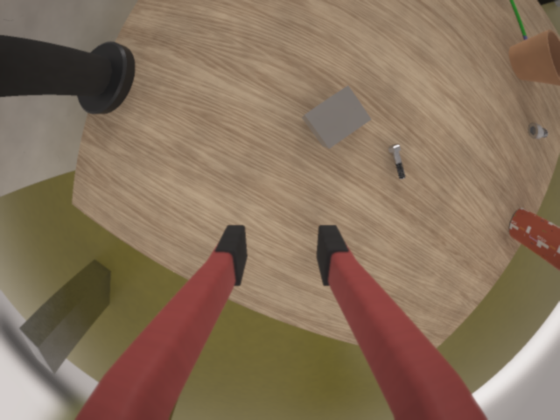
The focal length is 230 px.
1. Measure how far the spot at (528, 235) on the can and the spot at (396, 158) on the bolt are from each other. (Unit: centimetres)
26.3 cm
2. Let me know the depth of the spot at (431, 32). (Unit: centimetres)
16.3 cm
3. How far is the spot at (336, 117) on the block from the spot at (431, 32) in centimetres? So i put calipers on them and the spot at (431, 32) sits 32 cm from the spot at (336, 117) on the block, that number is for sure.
32 cm
